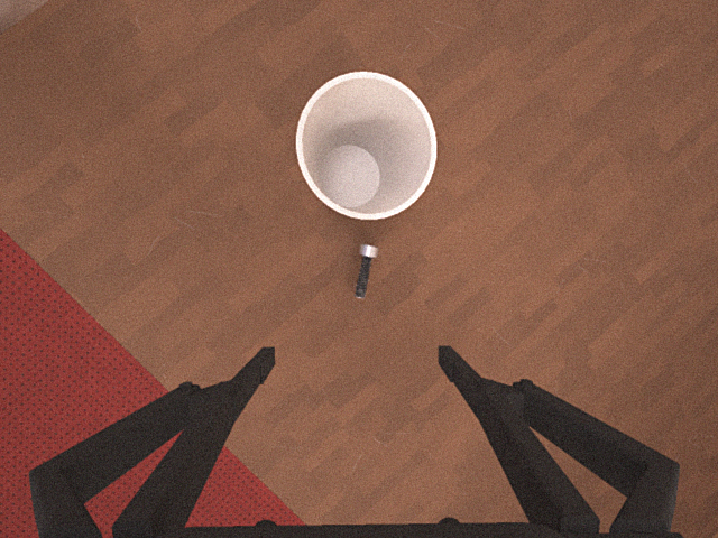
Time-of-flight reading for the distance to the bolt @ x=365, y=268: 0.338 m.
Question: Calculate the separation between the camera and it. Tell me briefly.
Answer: Based on your figure, 0.338 m.

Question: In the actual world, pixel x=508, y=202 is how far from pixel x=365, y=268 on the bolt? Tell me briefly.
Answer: Straight line: 0.195 m.

